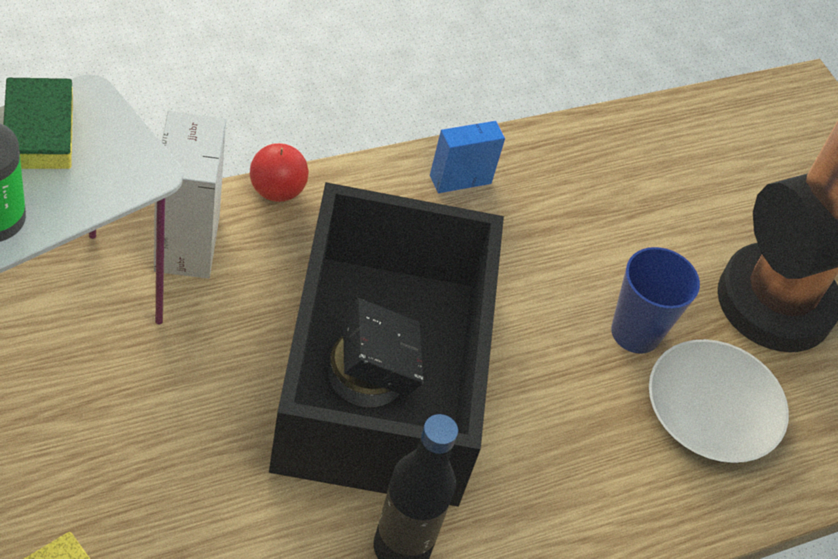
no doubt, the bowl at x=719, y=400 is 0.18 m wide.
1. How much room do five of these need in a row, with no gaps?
That comes to 0.9 m.
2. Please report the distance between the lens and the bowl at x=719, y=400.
The depth is 1.78 m.
